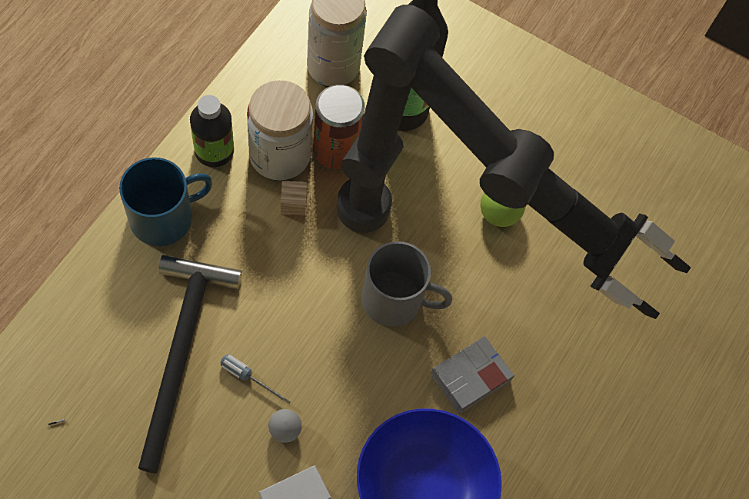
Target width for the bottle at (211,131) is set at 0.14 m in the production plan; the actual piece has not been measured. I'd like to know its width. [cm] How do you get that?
Distance ≈ 139.3 cm
Edge pixels: (191, 133), (231, 128)
Apparent span = √((231 − 191)² + (133 − 128)²) = 40 px
Focal length ≈ 1020 px
Physical span = distance × apparent span ÷ focal length = 139.3 × 40 ÷ 1020 = 5.5 cm
